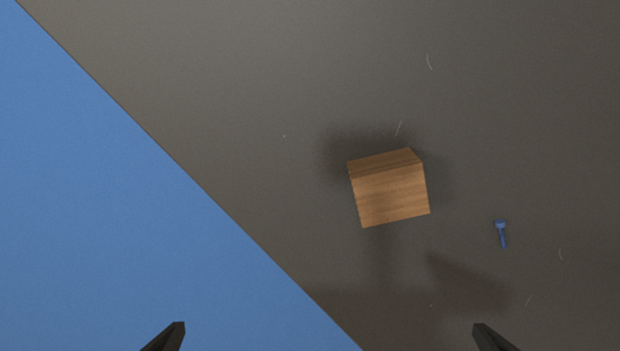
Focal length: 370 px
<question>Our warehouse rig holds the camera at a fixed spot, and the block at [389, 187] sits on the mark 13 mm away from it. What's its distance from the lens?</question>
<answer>Roughly 236 mm. The 13 mm figure must have the wrong number or unit.</answer>
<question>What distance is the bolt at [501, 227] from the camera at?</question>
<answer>around 278 mm</answer>
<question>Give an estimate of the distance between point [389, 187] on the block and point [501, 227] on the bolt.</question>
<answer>around 108 mm</answer>
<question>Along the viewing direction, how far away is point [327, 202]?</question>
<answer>around 281 mm</answer>
